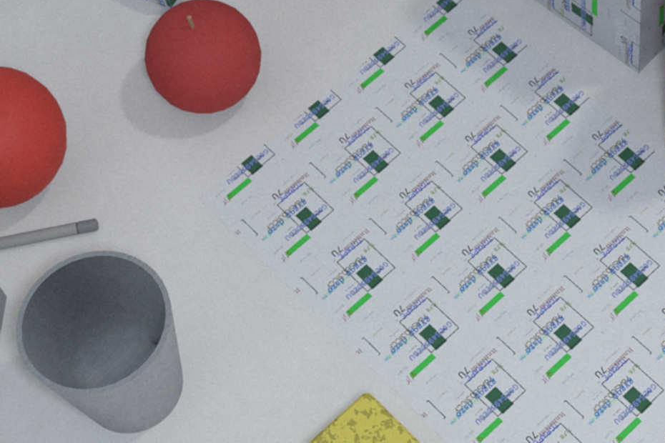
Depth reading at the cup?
approximately 99.2 centimeters
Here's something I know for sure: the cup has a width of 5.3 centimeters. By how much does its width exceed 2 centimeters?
3.3 centimeters
